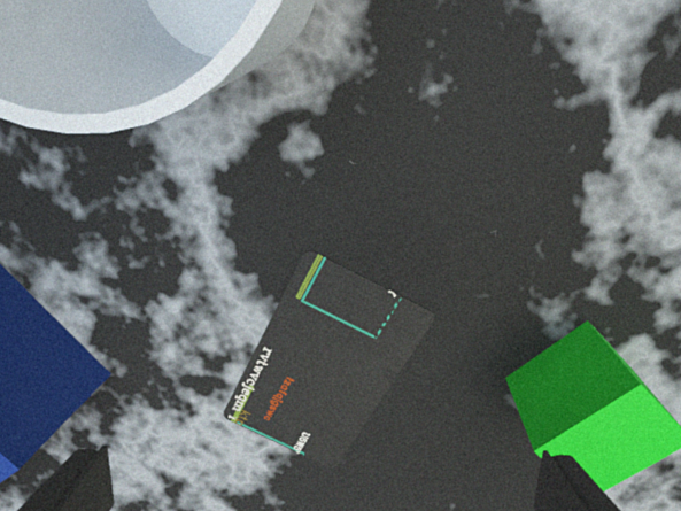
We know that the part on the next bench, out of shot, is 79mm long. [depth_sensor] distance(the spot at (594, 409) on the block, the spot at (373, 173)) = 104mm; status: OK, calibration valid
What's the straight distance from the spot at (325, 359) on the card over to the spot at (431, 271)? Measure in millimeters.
57
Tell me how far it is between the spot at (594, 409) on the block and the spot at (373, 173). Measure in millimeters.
104
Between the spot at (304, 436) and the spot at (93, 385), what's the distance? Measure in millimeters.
92
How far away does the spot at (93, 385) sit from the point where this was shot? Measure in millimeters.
197
